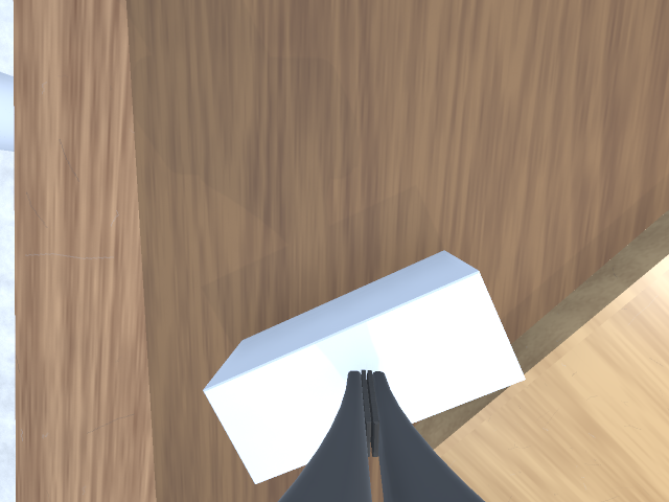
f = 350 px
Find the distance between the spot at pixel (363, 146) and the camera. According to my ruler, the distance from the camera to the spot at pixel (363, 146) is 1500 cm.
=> I think there's been a mix-up: it looks like 19.9 cm, not 1500 cm.
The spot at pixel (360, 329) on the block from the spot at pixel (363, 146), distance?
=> 10.5 cm
